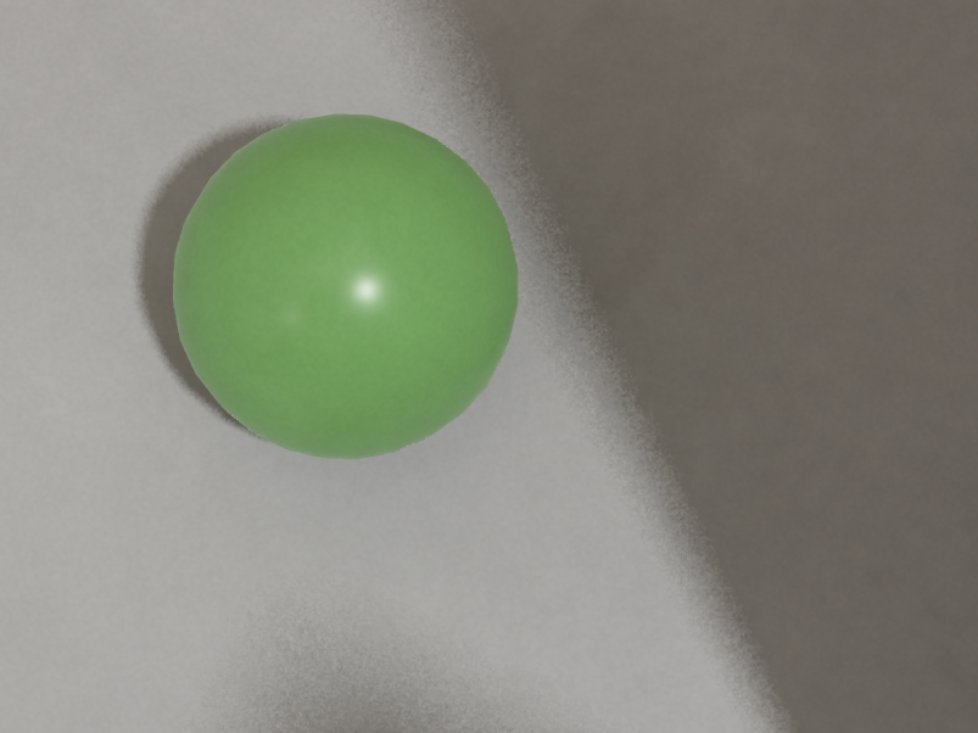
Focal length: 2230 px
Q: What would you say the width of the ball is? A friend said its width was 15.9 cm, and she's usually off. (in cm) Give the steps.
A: Depth ≈ 24.9 cm
Edge pixels: (173, 286), (517, 286)
Apparent size = 517 − 173 = 344 px
Physical size = depth × apparent size ÷ focal length = 24.9 × 344 ÷ 2230 = 3.8 cm
